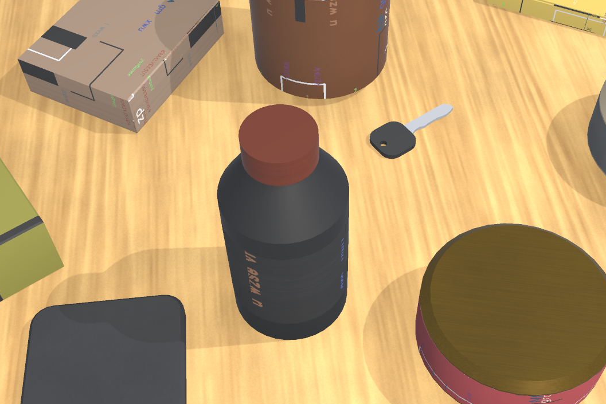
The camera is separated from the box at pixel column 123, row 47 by 18 in.
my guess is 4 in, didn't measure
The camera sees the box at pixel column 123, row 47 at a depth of 18 in.
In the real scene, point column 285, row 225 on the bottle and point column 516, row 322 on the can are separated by 4 in, point to point.
